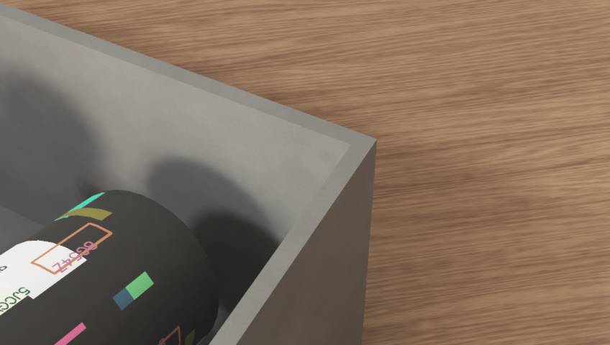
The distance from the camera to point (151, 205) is 0.339 meters.
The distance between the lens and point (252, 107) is 0.333 meters.
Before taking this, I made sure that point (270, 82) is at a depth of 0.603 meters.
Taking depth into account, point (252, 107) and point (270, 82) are 0.273 meters apart.
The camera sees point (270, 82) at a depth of 0.603 meters.
